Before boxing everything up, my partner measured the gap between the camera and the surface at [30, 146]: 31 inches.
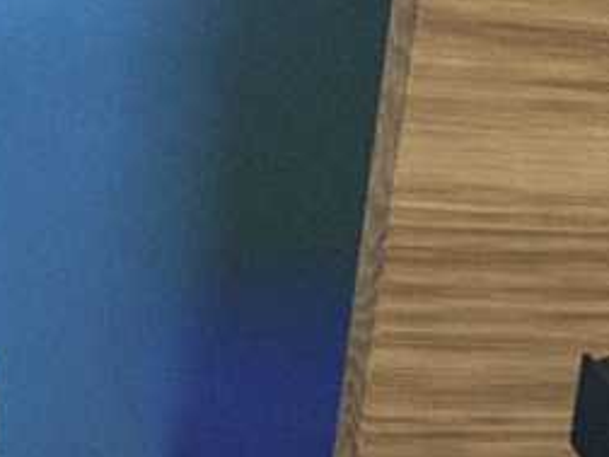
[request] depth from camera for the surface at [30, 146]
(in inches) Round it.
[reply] 31 inches
